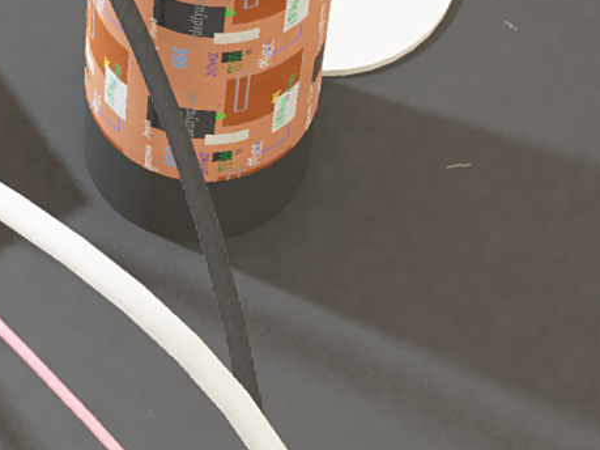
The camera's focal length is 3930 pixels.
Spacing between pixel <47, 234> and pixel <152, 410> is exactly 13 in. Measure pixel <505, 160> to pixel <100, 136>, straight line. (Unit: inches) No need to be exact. It comes to 6 in.
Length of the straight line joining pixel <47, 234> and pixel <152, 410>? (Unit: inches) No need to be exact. You said it's 13 in.
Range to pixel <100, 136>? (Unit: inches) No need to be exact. It's 55 in away.
